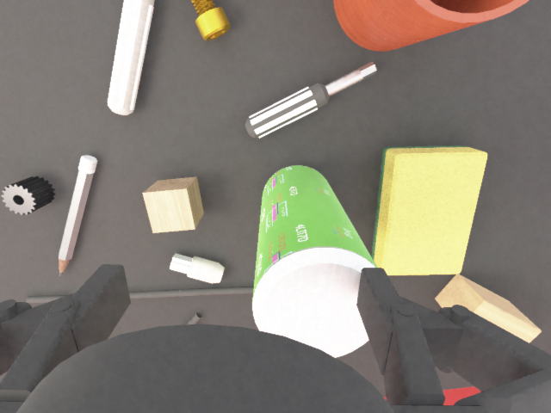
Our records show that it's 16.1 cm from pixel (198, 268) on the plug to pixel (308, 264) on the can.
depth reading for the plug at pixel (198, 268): 25 cm.
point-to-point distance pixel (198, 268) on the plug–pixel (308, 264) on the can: 16.1 cm.
